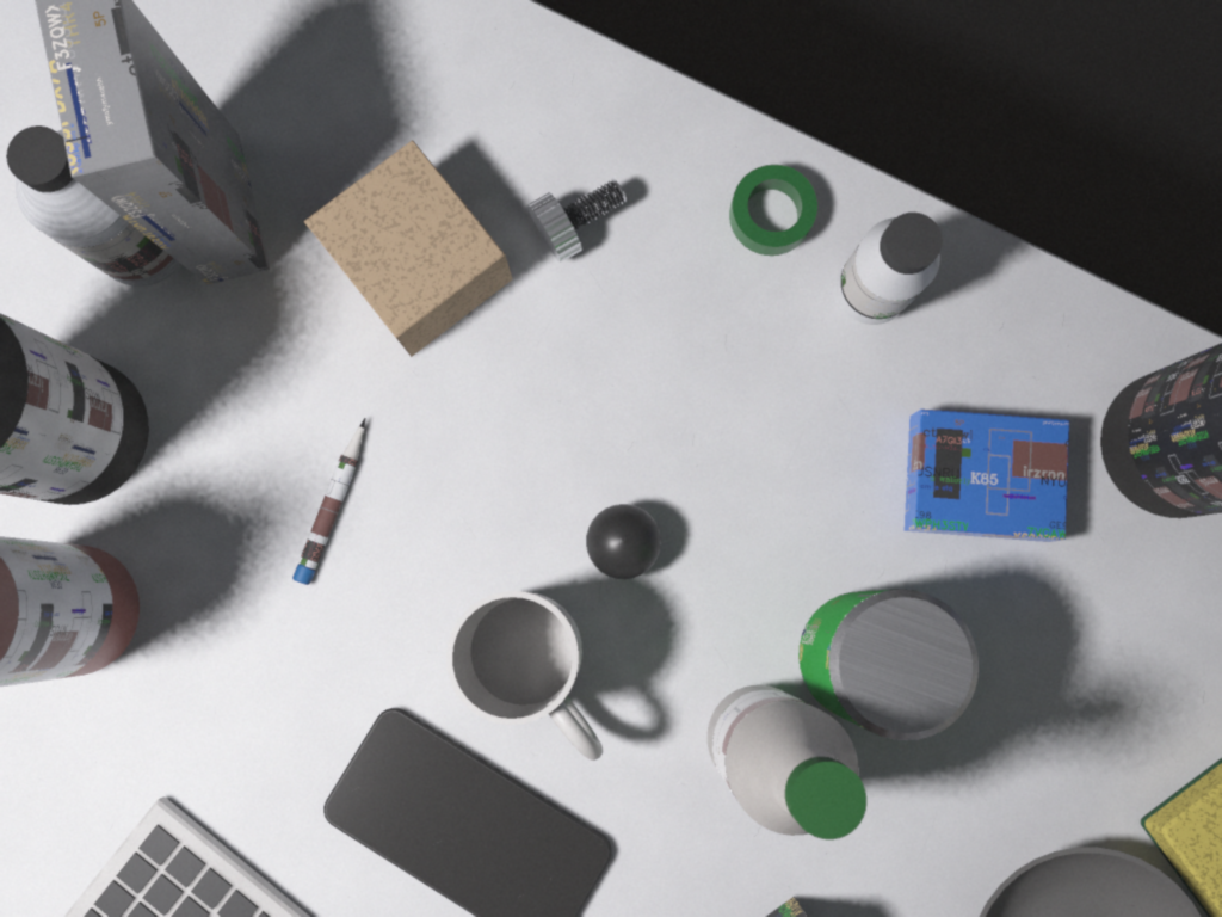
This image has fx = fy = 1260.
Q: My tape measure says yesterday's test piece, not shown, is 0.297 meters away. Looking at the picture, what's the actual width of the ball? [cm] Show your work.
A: Depth ≈ 69.9 cm
Opposite edges: (586, 541), (660, 541)
Size in the image = 660 − 586 = 74 px
Real size = depth × size in the image / focal length = 69.9 × 74 / 1260 = 4.1 cm
